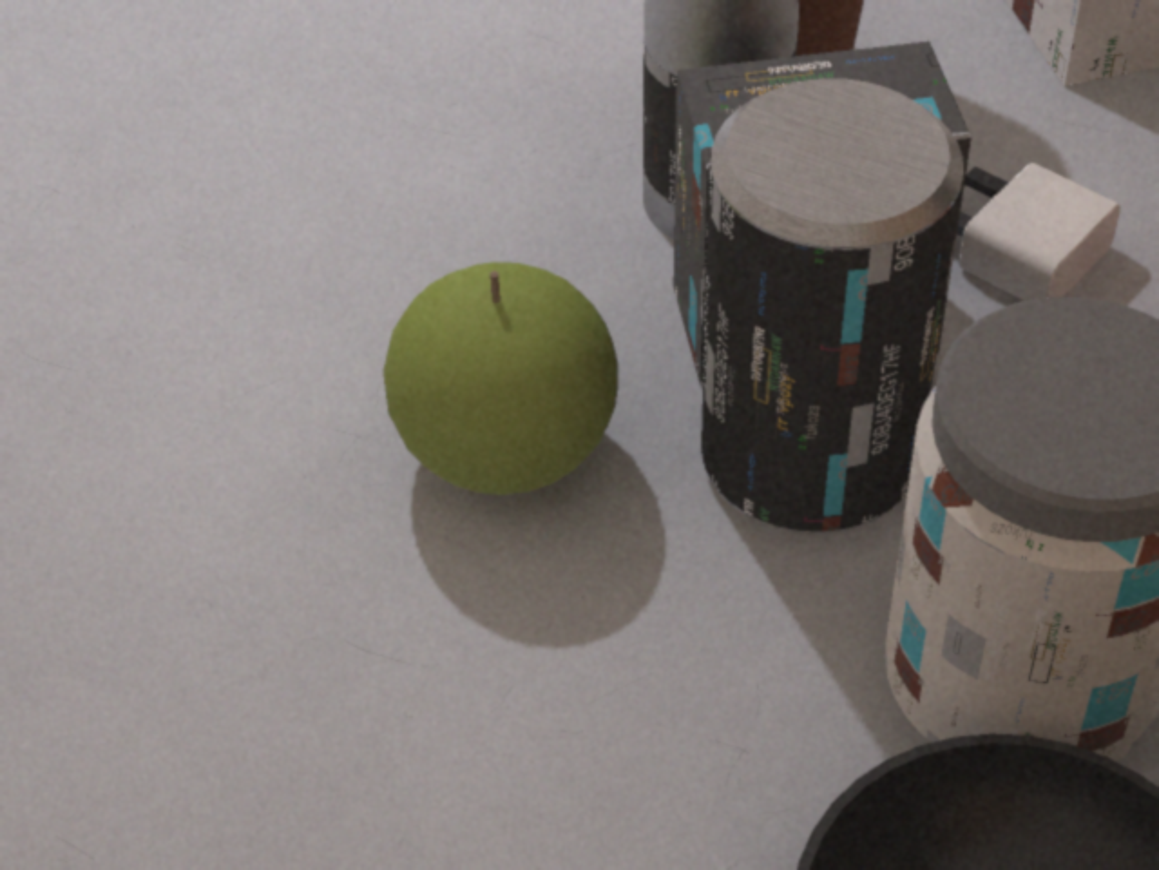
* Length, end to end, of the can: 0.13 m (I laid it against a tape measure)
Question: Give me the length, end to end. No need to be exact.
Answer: 0.13 m

